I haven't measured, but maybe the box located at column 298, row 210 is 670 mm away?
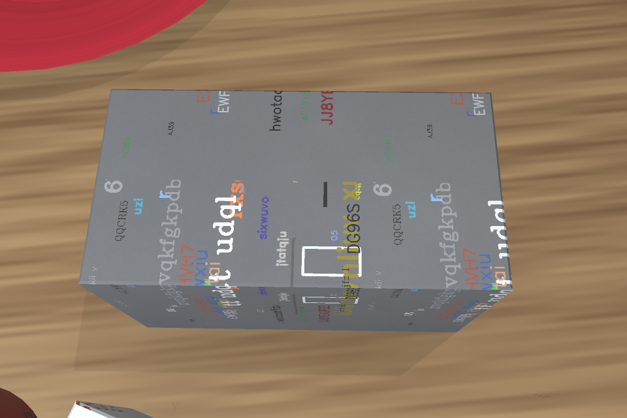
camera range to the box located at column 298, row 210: 170 mm
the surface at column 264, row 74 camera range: 273 mm
